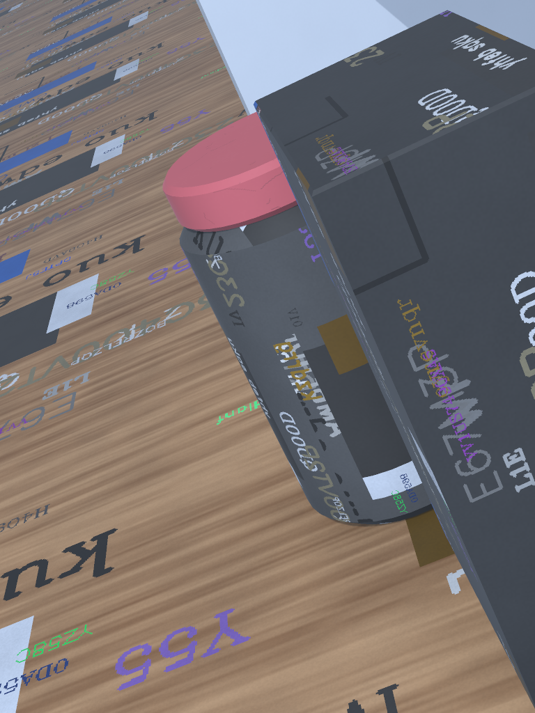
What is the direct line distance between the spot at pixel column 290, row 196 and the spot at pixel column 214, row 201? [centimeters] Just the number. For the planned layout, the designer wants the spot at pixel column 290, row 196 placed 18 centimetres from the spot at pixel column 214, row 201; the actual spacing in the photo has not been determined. 2
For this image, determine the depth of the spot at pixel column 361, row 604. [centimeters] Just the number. 36
